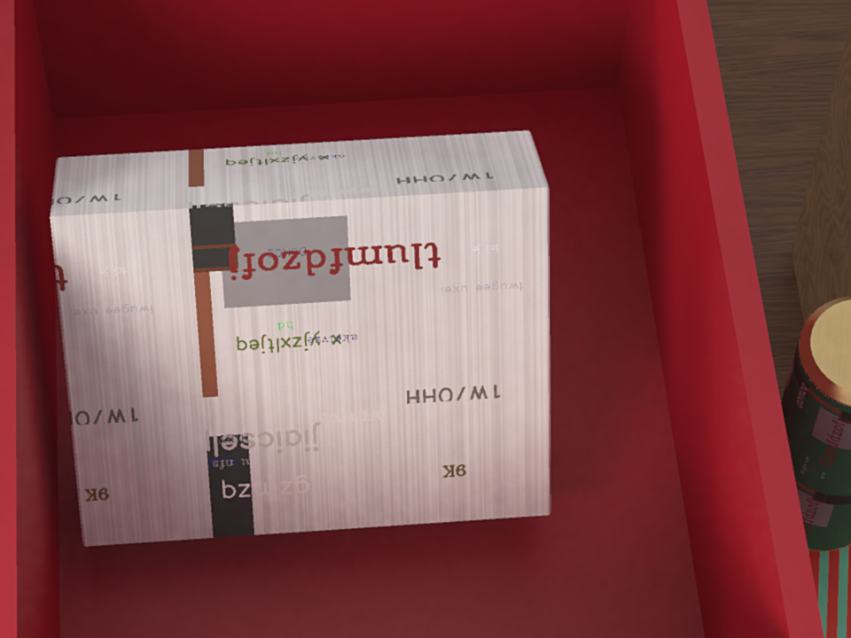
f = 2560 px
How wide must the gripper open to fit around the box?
0.198 m

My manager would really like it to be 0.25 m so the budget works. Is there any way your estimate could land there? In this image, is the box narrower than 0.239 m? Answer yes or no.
yes

